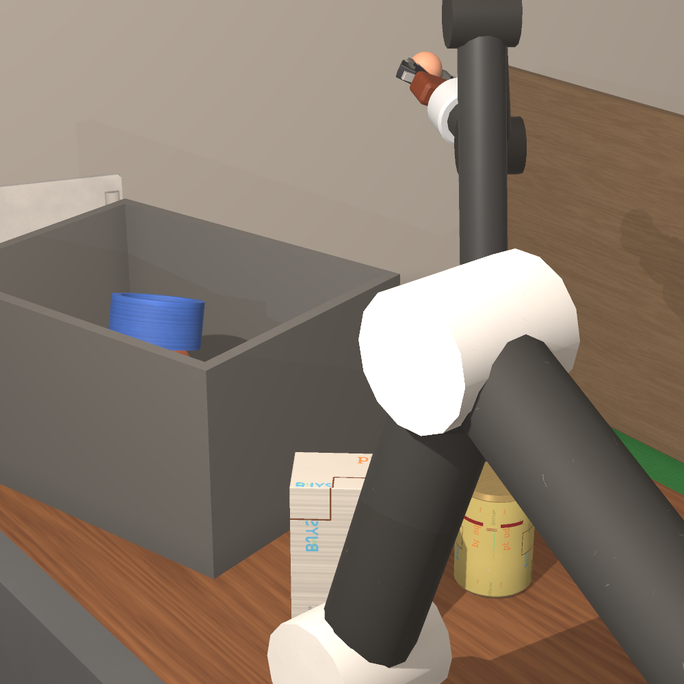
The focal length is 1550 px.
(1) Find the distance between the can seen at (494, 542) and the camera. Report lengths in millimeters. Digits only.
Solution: 1422
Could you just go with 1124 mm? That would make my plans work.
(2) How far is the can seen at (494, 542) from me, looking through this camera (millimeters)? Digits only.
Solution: 1422
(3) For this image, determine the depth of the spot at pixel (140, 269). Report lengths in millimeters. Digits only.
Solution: 1834
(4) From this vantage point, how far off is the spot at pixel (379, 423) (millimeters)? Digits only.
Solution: 1651
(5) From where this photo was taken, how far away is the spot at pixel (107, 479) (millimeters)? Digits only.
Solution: 1532
